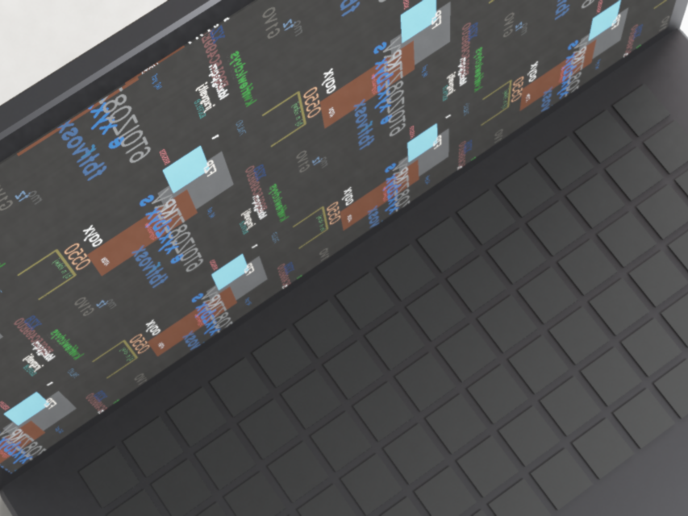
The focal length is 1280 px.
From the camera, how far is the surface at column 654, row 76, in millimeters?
509 mm

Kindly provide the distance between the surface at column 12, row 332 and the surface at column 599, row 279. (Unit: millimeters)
223 mm

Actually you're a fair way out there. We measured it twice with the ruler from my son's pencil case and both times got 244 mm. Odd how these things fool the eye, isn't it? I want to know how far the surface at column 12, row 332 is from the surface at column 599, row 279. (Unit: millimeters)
244 mm

